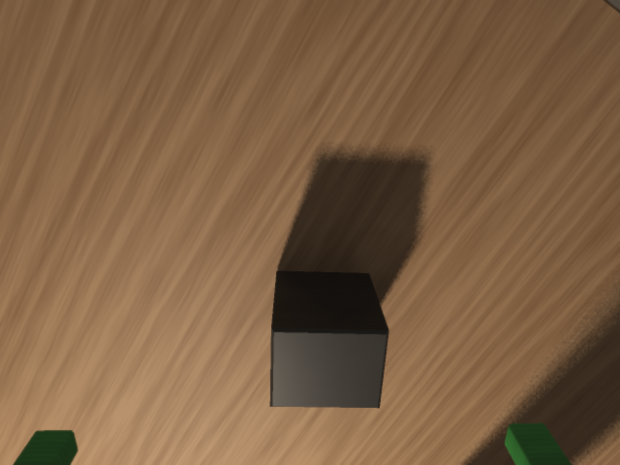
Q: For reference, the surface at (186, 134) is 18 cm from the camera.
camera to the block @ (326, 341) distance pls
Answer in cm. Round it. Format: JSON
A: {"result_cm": 16}
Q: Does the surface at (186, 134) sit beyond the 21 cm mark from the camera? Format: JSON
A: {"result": false}
